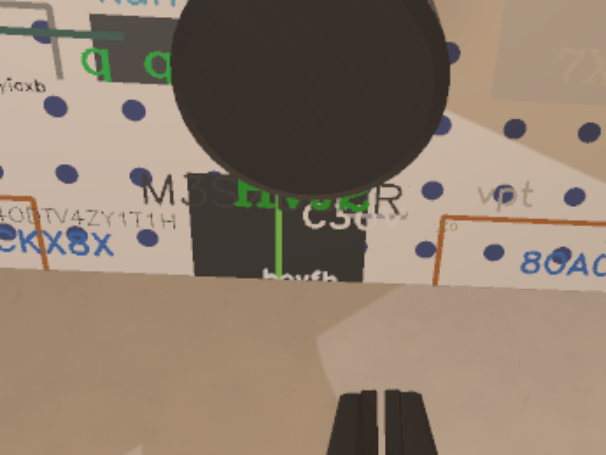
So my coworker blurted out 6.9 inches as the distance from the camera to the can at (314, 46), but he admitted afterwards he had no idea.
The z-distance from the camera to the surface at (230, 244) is 13.3 inches.
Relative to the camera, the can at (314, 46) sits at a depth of 6.1 inches.
